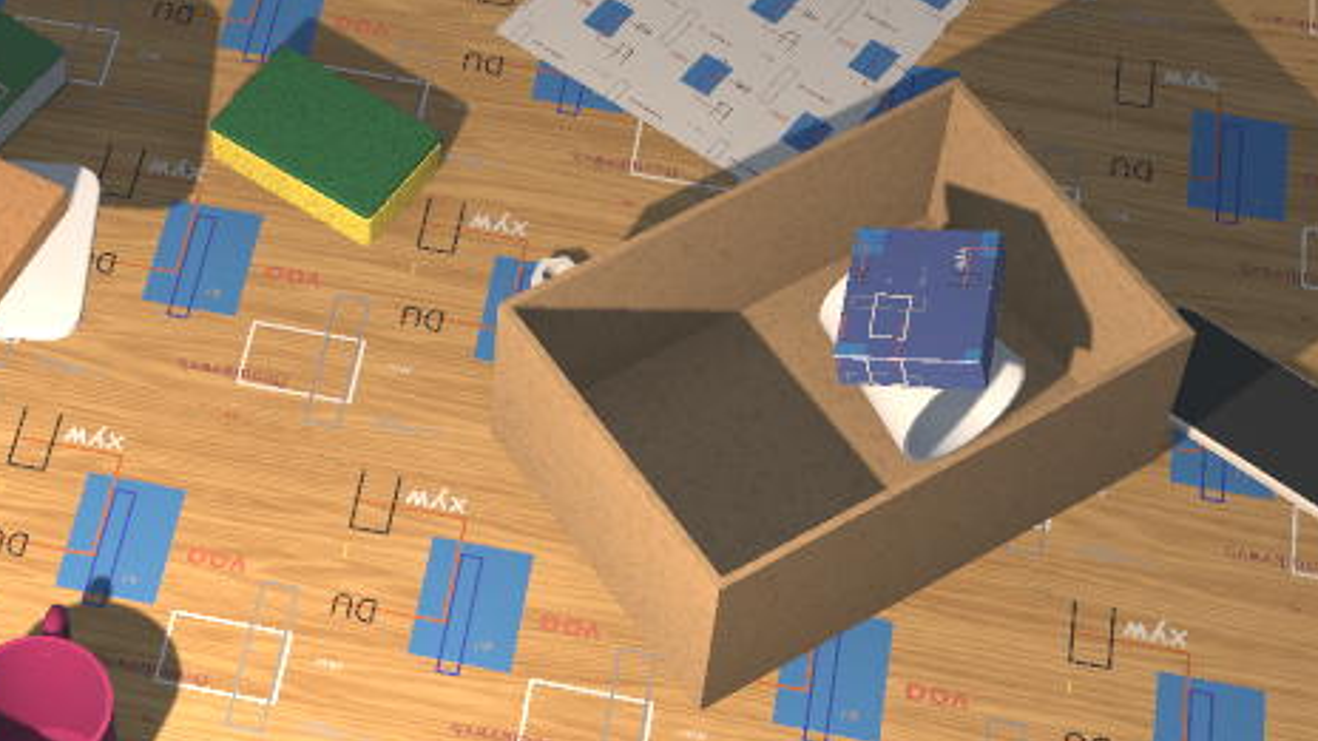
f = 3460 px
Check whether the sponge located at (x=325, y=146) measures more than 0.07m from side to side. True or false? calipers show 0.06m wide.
false
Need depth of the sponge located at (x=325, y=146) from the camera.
1.47m
